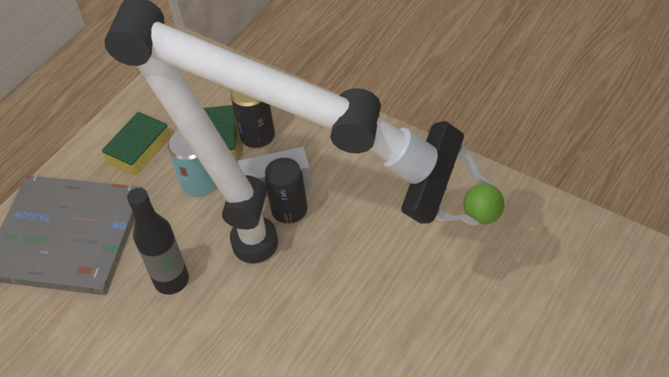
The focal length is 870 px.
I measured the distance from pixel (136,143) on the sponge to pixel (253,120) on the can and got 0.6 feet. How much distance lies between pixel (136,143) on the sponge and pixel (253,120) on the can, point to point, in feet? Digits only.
0.6
